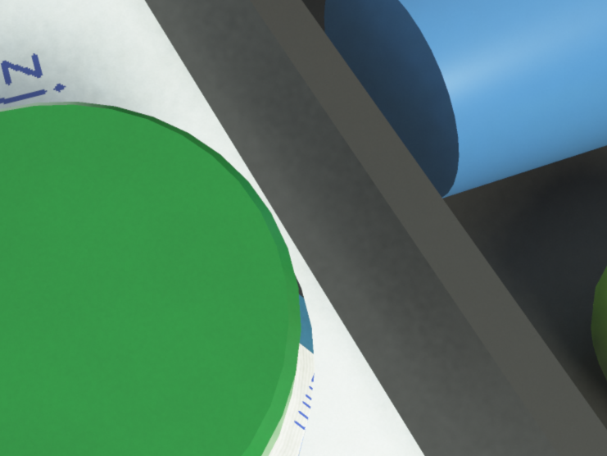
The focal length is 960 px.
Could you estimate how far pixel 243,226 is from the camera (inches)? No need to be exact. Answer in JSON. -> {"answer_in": 6}
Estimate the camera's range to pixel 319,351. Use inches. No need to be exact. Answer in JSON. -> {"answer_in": 10}
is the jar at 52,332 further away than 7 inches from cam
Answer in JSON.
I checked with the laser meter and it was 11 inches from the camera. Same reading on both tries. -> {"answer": true}
